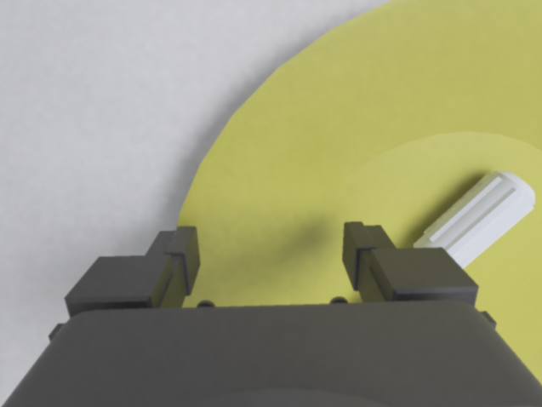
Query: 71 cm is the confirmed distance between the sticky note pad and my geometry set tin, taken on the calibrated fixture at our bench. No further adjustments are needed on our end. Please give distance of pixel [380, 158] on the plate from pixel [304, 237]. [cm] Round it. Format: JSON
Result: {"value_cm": 5}
